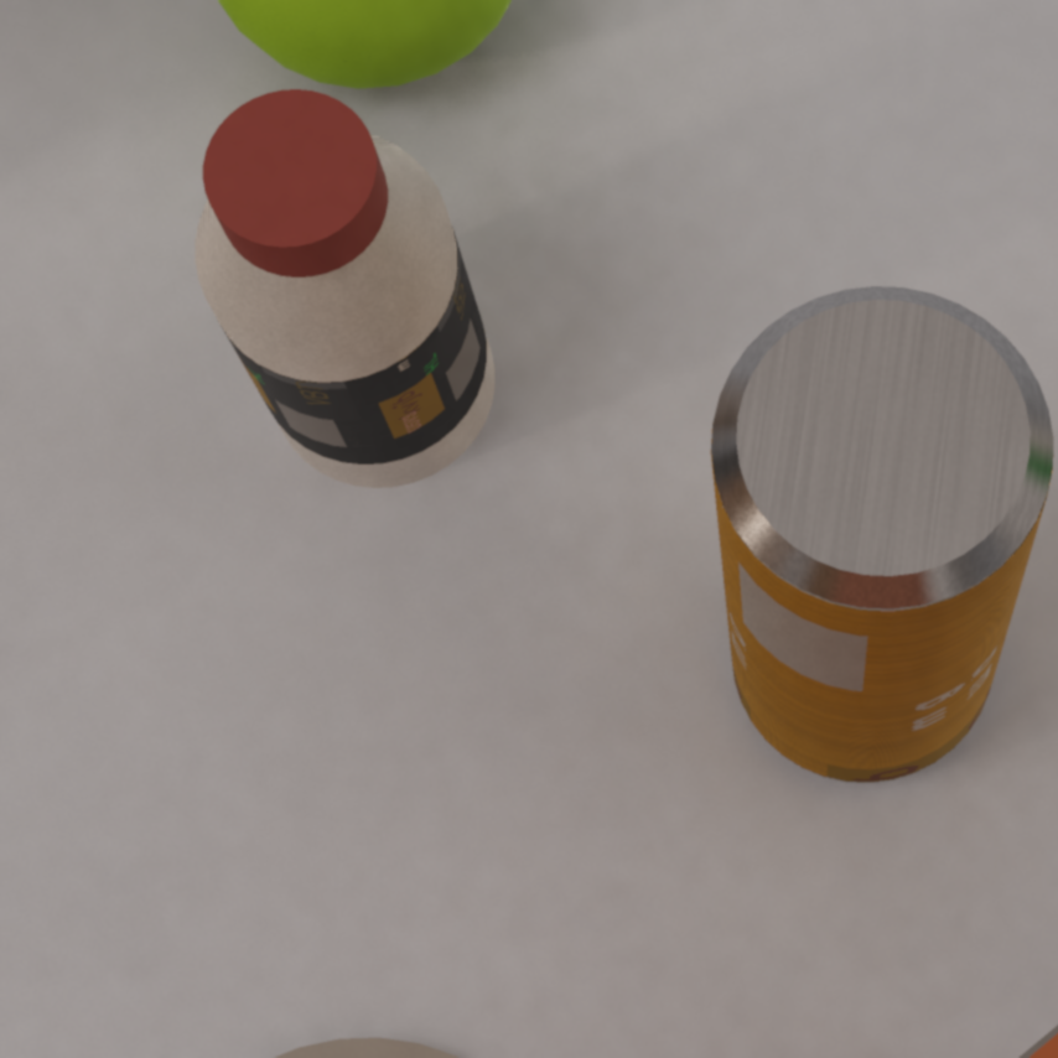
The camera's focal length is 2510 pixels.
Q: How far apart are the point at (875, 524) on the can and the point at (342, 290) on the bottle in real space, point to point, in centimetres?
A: 12.1
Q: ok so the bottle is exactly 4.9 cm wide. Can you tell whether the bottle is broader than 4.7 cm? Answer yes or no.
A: yes
